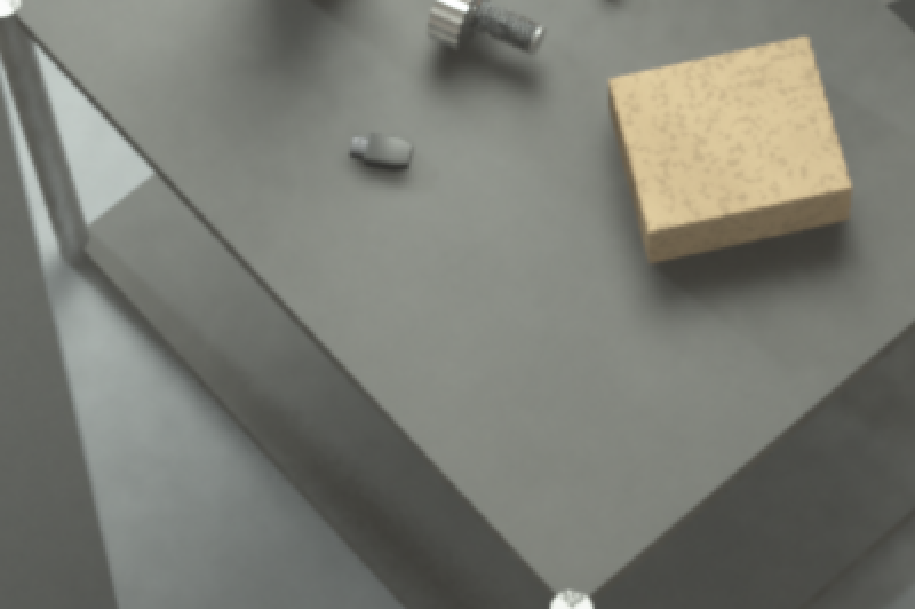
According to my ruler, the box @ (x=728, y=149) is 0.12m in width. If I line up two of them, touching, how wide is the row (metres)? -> 0.24
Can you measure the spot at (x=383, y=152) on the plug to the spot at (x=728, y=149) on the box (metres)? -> 0.2
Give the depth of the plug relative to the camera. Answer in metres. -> 2.49
